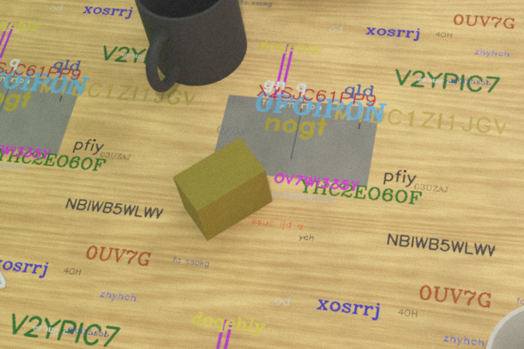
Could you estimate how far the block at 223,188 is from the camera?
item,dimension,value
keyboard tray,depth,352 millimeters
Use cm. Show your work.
Physical span ≈ 7.1 cm
Edge pixels: (186, 210), (261, 165)
Apparent span = sqrt((261 - 186)^2 + (210 - 165)^2) = 87 px
Focal length ≈ 1040 px
Distance from the camera = focal length * physical span / apparent span = 1040 * 7.1 / 87 = 84.9 cm
